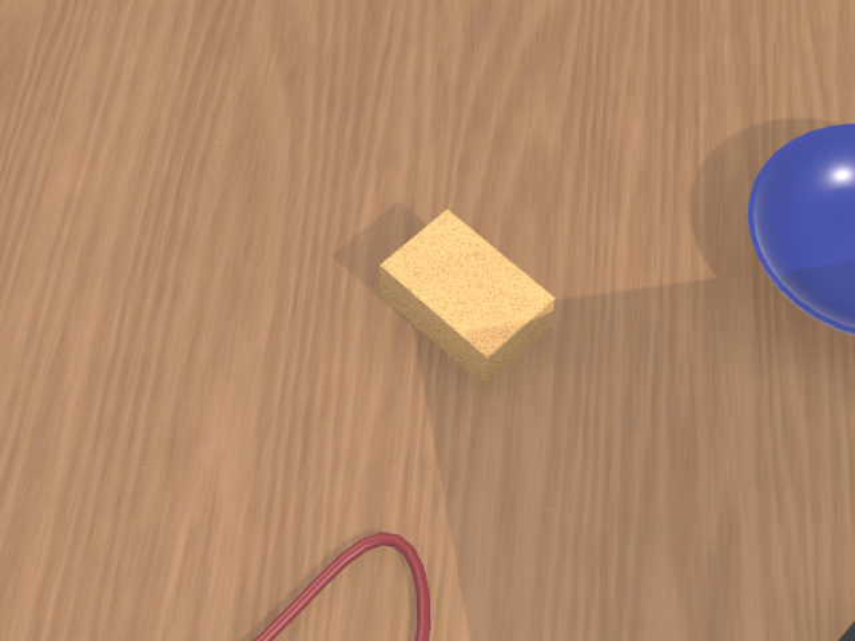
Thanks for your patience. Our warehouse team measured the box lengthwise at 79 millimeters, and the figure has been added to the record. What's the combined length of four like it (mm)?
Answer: 316
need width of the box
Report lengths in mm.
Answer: 55
